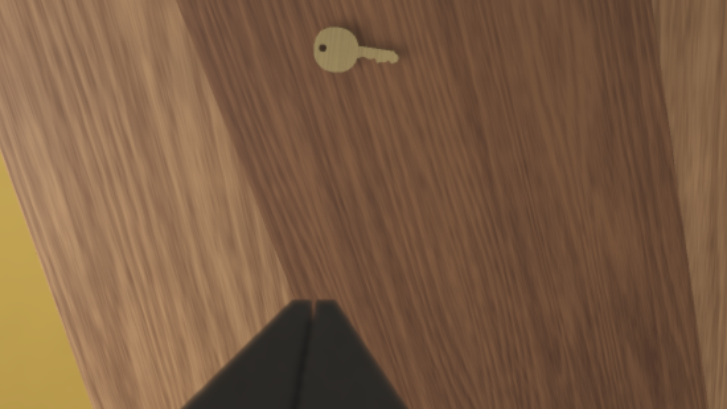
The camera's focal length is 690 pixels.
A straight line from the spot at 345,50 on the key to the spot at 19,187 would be 19.8 cm long.
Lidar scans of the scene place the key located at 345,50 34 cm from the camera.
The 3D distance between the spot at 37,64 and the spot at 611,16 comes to 28.4 cm.
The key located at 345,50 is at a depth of 34 cm.
